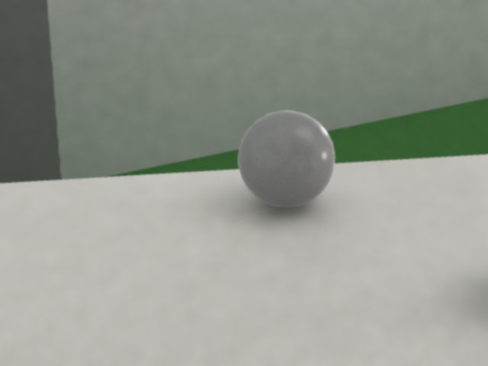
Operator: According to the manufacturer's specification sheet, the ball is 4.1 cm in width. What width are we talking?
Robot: 4.1 cm
